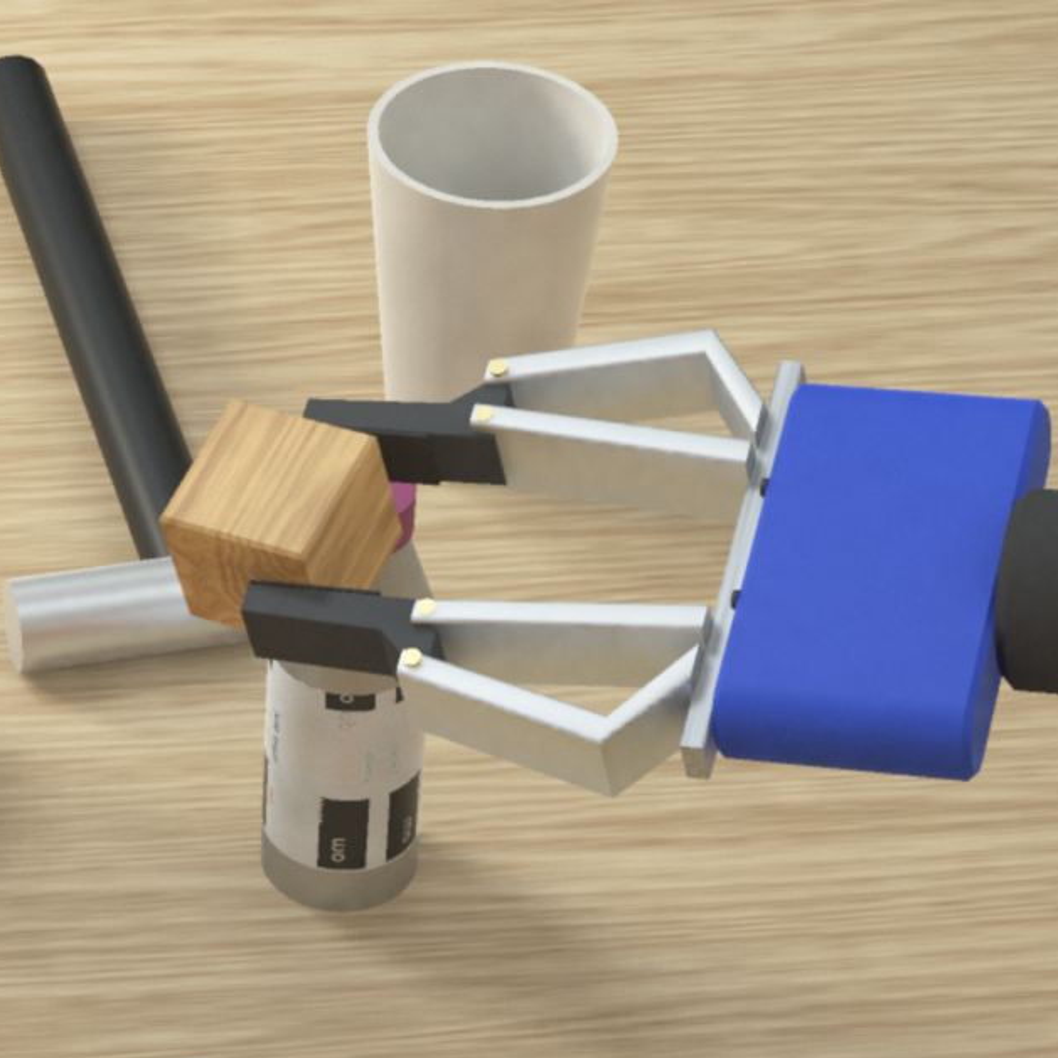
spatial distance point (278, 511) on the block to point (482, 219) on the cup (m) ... 0.26
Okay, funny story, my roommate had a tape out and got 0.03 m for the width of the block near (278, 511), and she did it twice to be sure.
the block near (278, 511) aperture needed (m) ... 0.03
